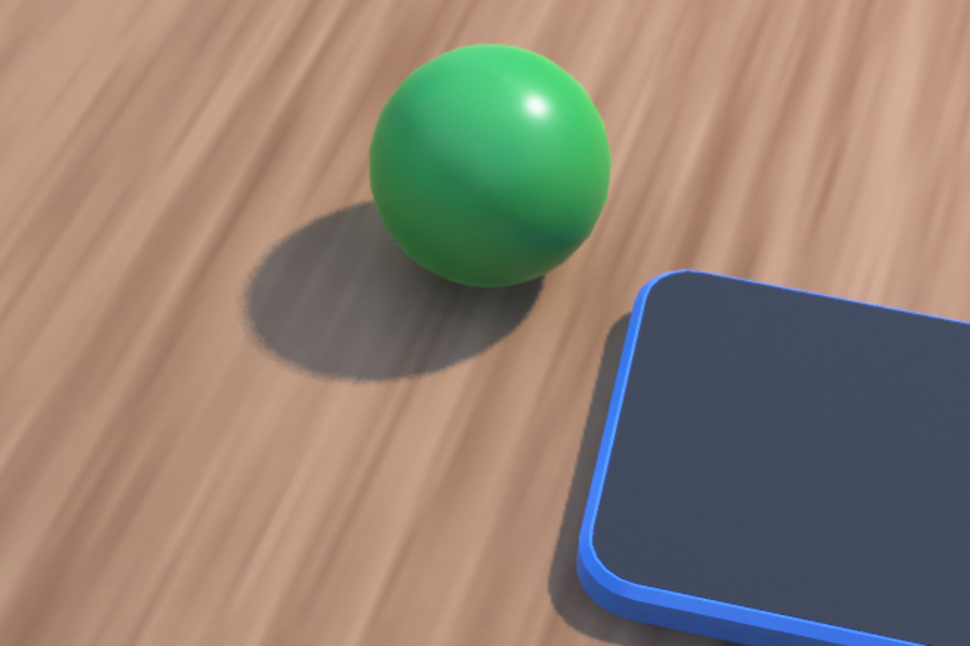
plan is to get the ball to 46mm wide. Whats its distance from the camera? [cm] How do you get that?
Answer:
Actual span ~ 4.2 cm
Endpoints: (369, 165), (610, 165)
Span in pixels = 610 - 369 = 241 px
Focal length ~ 2530 px
Distance from the camera = focal length * actual span / span in pixels = 2530 * 4.2 / 241 = 44.1 cm
